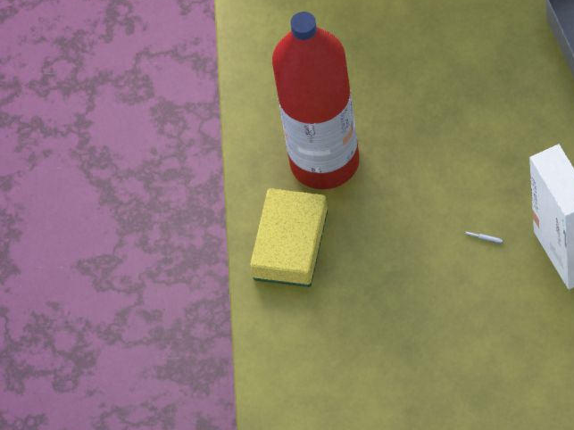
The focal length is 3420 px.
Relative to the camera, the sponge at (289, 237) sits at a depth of 4.19 m.
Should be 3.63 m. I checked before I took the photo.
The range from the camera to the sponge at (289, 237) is 3.63 m.
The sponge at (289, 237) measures 0.07 m across.
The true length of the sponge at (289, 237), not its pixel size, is 0.1 m.
